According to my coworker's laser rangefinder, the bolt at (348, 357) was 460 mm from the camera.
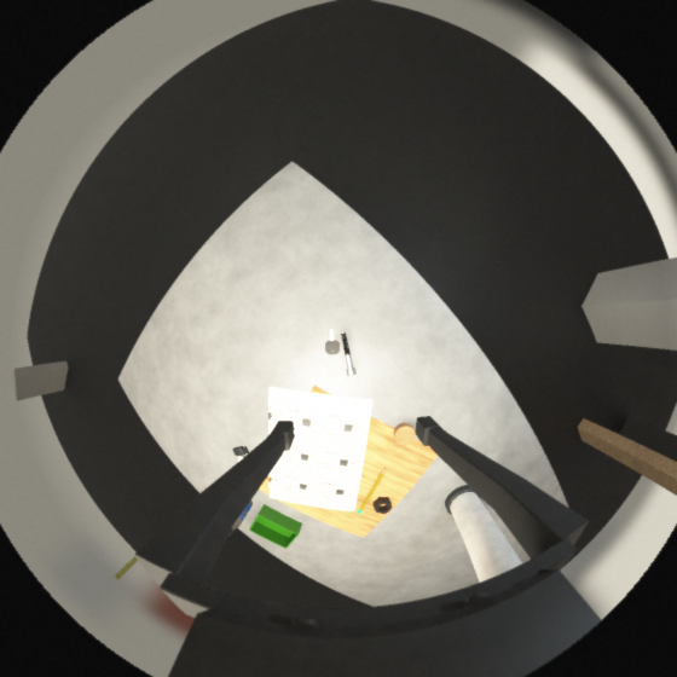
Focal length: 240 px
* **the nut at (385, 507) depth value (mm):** 477
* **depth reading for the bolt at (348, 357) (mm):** 460
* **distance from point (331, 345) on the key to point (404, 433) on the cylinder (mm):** 234
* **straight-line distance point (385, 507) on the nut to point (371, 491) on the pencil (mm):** 68
